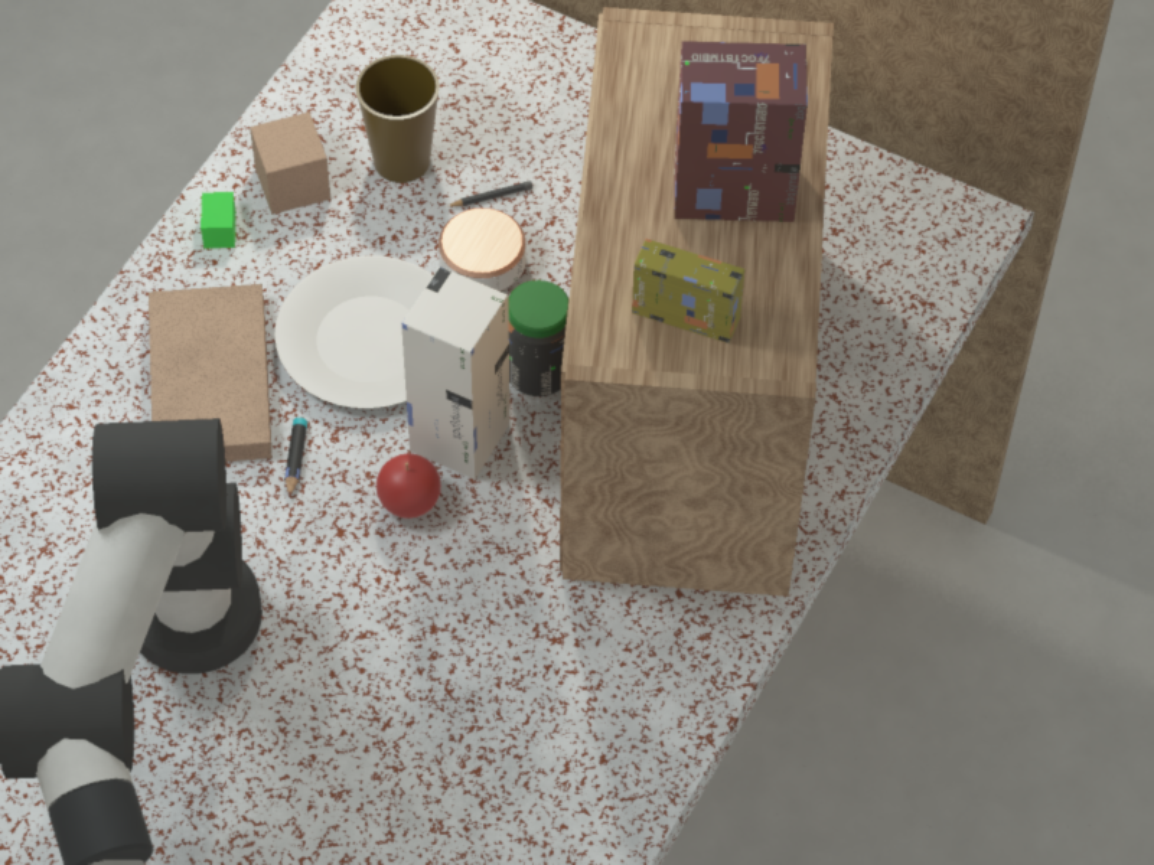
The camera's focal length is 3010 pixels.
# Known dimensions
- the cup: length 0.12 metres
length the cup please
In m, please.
0.12 metres.
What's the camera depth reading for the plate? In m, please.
2.72 metres.
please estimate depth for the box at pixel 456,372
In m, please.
2.51 metres.
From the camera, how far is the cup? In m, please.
2.82 metres.
